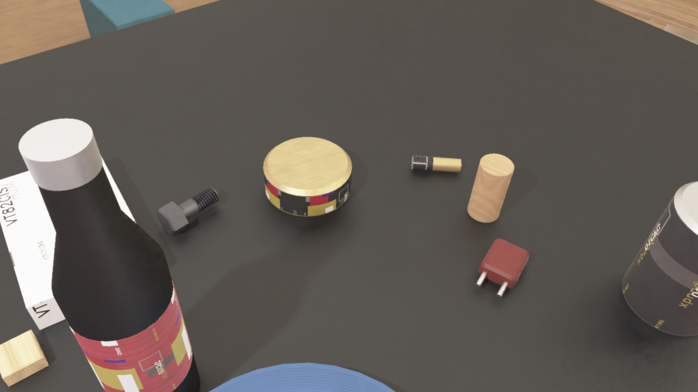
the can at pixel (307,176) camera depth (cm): 52.7
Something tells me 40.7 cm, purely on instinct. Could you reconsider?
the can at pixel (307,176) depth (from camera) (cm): 52.7
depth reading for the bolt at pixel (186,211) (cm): 51.2
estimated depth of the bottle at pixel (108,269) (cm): 28.3
